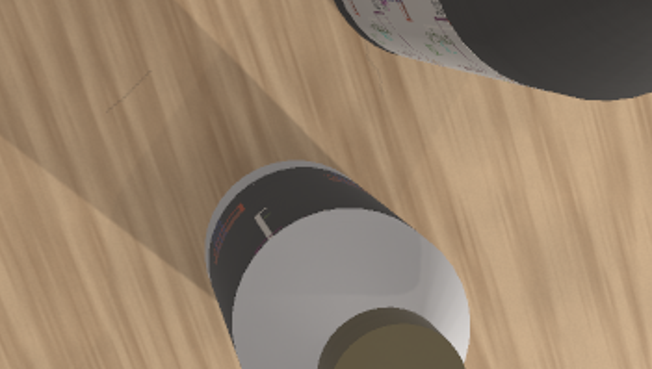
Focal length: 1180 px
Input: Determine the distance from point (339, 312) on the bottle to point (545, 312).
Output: roughly 6.2 in
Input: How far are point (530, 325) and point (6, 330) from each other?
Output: roughly 6.7 in
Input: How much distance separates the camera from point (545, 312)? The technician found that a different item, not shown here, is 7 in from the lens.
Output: roughly 15.6 in
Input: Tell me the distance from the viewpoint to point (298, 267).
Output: roughly 10.6 in
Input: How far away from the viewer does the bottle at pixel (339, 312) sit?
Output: roughly 10.1 in
